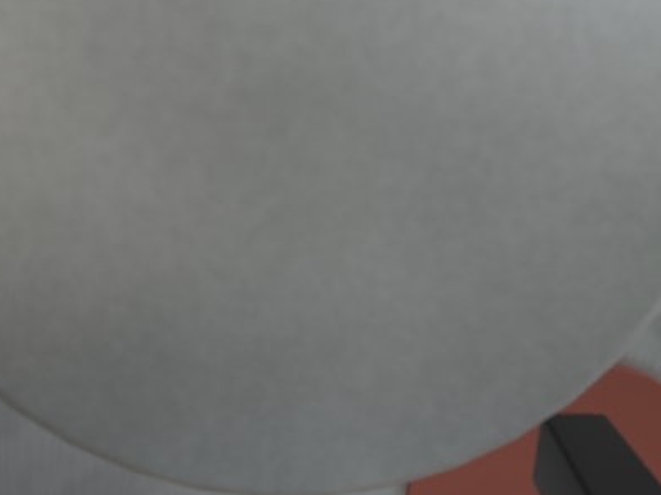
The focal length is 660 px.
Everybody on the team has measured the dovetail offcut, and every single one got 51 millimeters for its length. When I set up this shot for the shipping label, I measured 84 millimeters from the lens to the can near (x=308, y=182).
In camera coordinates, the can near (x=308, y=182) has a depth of 84 millimeters.
